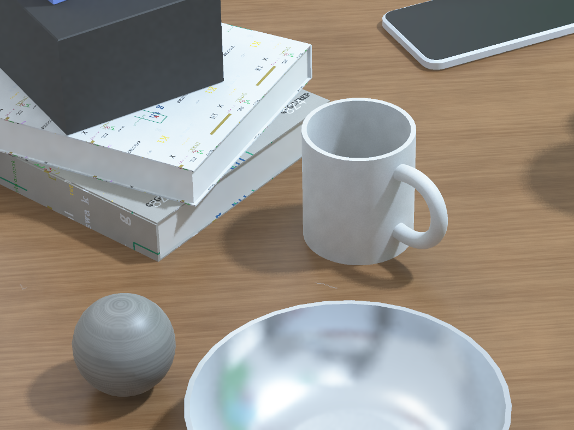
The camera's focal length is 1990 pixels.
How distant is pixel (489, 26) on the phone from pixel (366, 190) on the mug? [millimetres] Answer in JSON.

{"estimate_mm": 282}

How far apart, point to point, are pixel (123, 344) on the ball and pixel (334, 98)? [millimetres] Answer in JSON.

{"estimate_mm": 335}

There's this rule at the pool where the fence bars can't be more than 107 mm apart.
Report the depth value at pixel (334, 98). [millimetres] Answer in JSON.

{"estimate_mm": 1331}

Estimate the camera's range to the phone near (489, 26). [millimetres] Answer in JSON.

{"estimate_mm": 1387}

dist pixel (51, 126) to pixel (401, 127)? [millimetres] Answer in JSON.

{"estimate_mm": 213}

